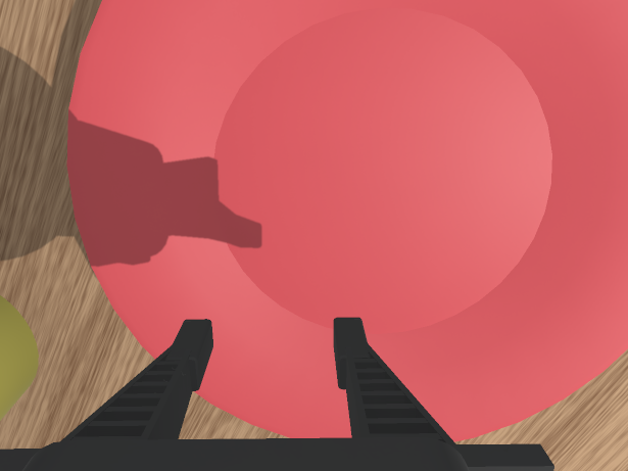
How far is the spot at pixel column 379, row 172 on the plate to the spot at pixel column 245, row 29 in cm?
around 6.8 centimeters

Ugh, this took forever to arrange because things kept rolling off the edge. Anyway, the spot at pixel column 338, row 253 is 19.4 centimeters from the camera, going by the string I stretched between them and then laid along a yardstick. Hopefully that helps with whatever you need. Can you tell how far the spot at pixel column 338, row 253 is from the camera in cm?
19.4 centimeters

